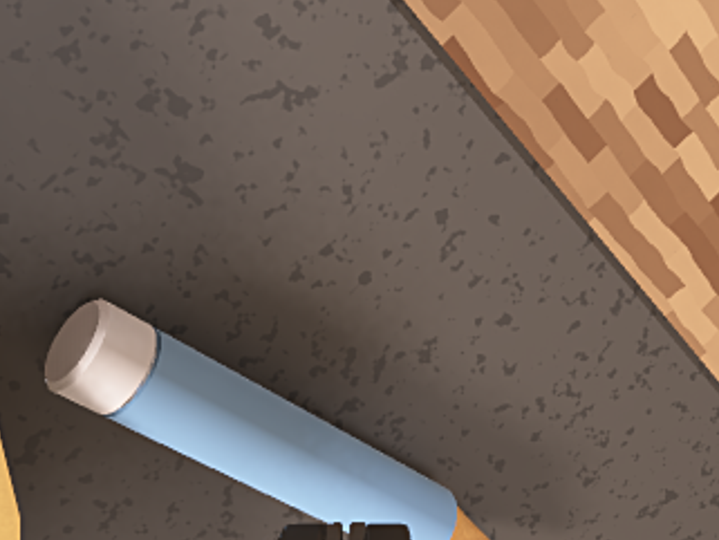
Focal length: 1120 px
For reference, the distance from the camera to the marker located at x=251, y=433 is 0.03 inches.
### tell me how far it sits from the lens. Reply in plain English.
That 0.03 inches doesn't fit this picture. I'd estimate 6.8 inches.

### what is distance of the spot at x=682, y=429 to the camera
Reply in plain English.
I'd say 9 inches.

